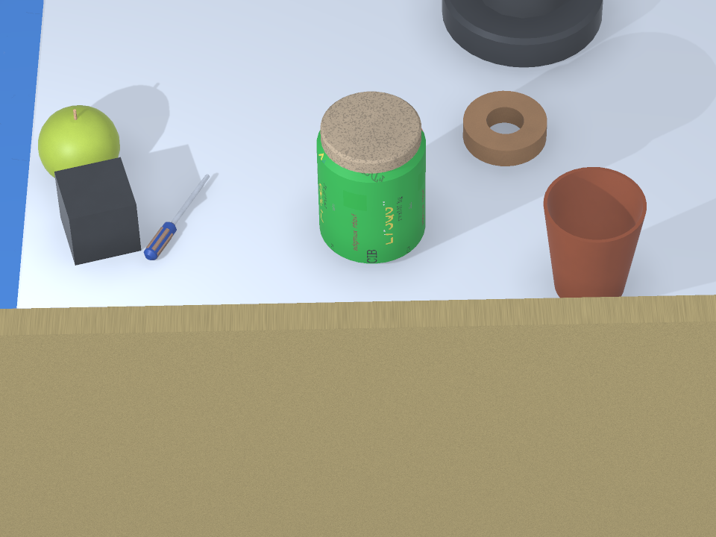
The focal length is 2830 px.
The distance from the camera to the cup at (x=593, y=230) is 2.3 m.
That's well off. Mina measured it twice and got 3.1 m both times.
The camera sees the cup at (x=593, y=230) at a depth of 3.1 m.
